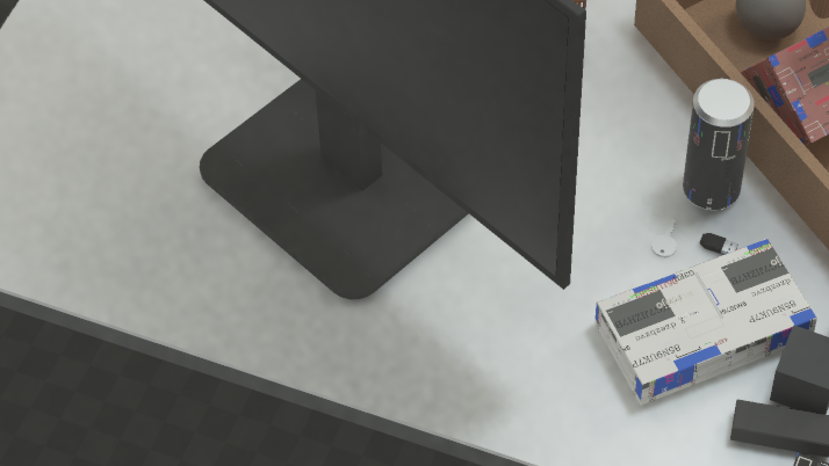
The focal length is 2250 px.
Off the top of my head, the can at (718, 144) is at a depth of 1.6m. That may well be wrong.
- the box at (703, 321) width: 0.1m
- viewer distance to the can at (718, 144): 2m
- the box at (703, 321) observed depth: 1.9m
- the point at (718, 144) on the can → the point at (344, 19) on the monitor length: 0.4m
